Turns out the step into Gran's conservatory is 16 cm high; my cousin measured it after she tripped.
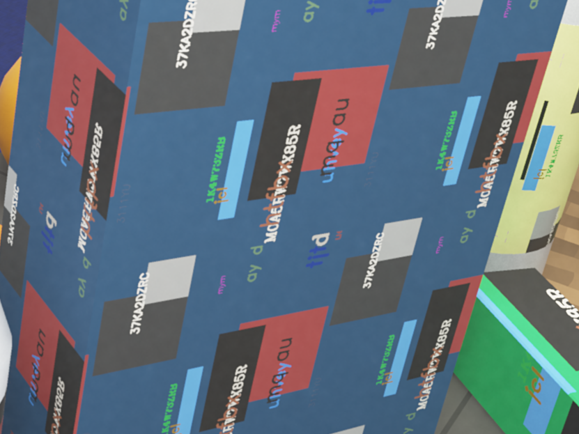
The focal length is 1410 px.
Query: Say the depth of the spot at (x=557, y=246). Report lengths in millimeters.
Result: 731
